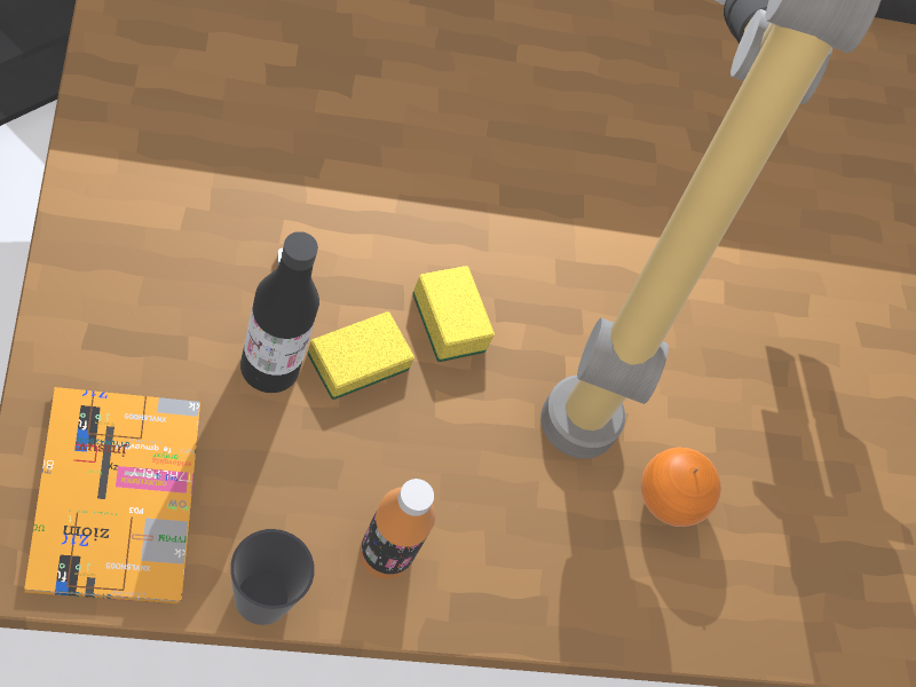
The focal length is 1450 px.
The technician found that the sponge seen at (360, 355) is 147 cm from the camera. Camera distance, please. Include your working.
Depth = 147.0 cm (your figure)
Answer: 147.0 cm
